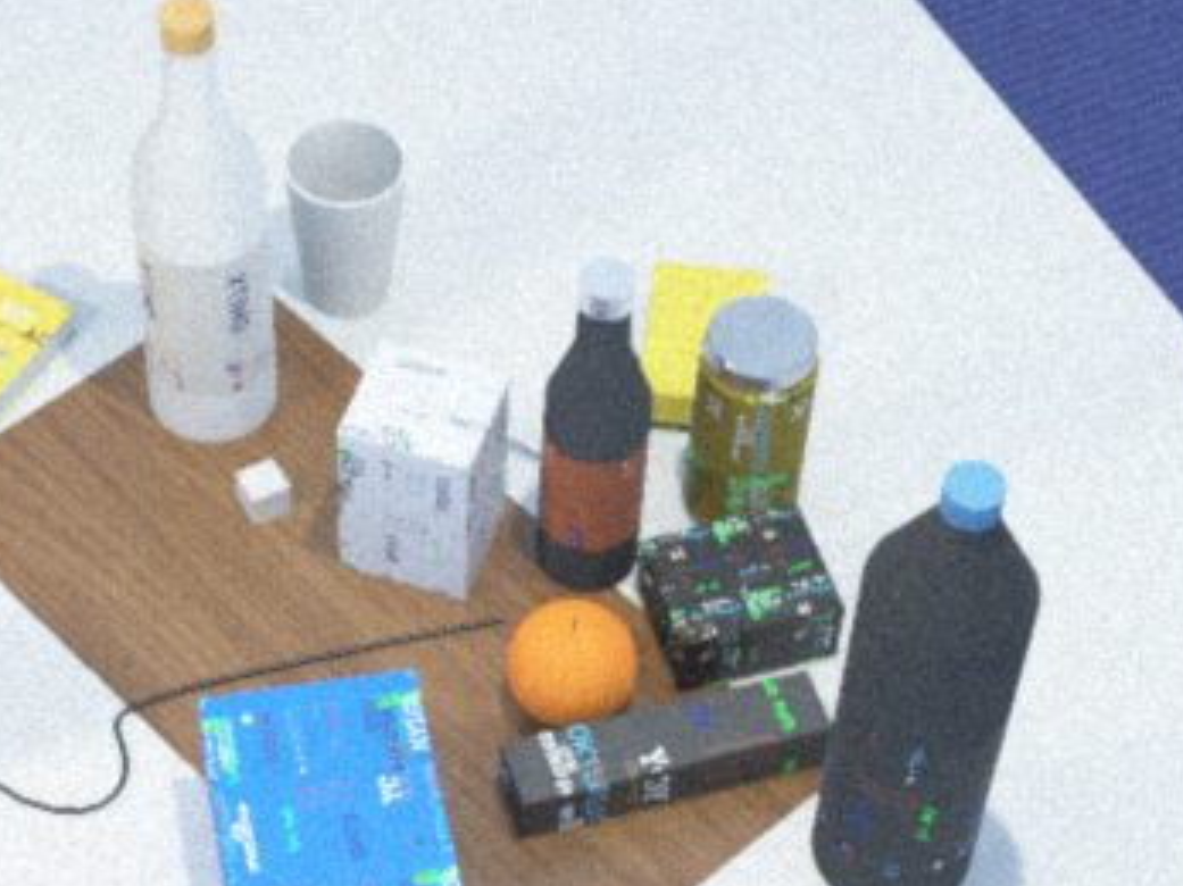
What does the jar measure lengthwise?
0.13 m
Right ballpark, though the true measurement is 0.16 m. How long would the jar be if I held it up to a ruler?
0.16 m
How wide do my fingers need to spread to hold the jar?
0.08 m
